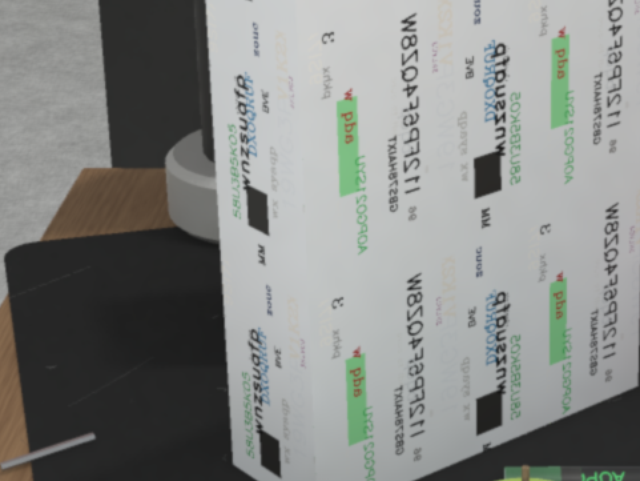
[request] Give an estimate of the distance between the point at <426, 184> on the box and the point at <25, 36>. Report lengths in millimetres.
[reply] ~2678 mm
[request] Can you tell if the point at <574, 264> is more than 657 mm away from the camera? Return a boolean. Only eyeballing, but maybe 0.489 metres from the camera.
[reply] True
